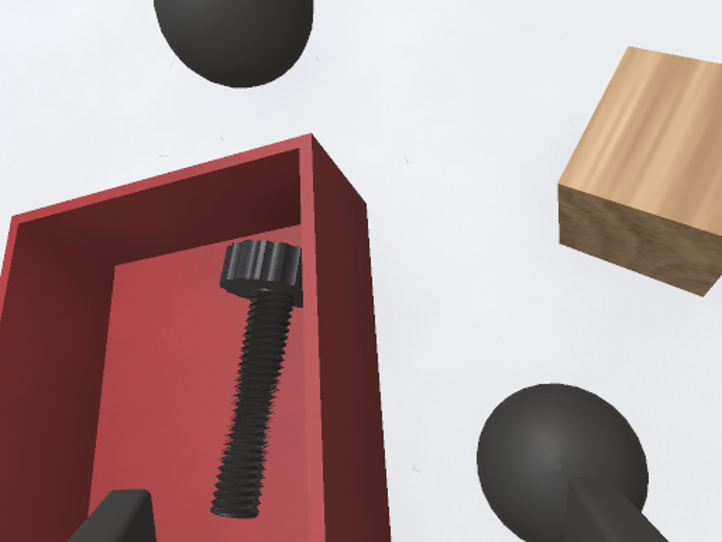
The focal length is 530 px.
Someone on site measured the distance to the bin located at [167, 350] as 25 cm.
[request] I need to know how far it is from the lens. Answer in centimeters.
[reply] 25 cm
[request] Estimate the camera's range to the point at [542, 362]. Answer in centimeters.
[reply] 19.5 cm
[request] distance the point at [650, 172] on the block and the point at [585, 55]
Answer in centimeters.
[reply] 9.9 cm
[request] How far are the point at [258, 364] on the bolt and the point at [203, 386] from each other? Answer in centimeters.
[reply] 5.2 cm
